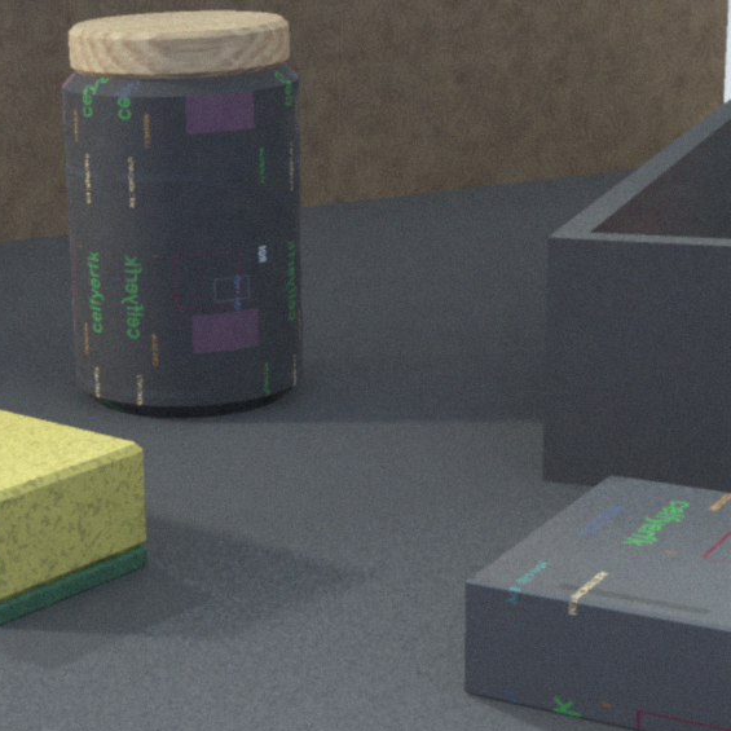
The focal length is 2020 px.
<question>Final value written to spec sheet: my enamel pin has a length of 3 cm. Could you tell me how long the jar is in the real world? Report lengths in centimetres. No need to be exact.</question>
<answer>I'd say 14 cm.</answer>
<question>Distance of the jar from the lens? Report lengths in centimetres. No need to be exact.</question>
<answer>67 cm, roughly.</answer>
